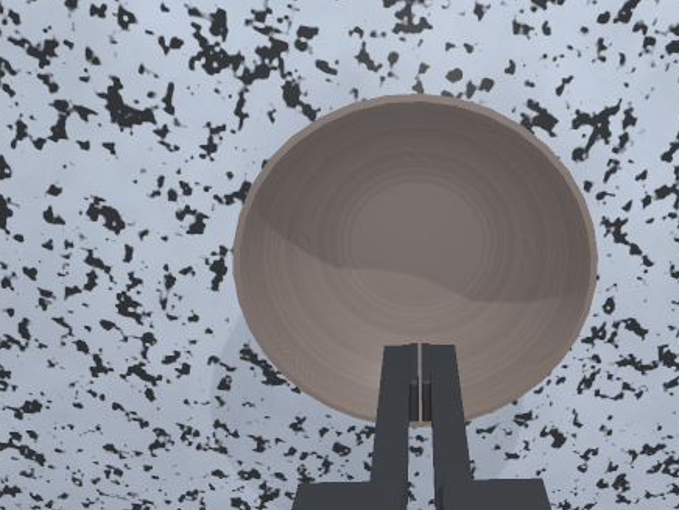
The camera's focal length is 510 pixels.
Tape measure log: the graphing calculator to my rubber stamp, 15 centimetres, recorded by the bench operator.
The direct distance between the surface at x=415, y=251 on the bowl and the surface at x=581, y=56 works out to 12 centimetres.
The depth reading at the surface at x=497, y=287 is 26 centimetres.
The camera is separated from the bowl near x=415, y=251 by 26 centimetres.
